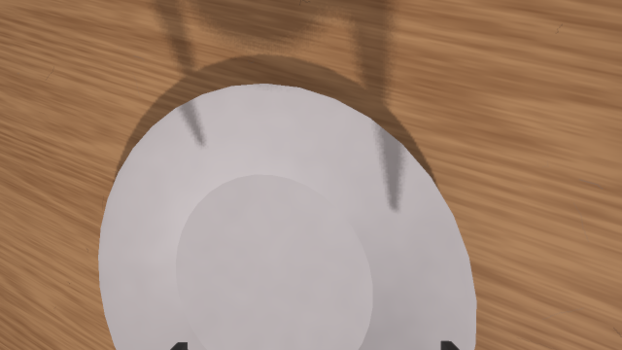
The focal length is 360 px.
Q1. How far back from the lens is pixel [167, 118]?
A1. around 168 mm

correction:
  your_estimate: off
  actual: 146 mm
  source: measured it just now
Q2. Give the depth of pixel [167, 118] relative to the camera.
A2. 146 mm

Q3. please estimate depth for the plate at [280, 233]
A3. around 144 mm

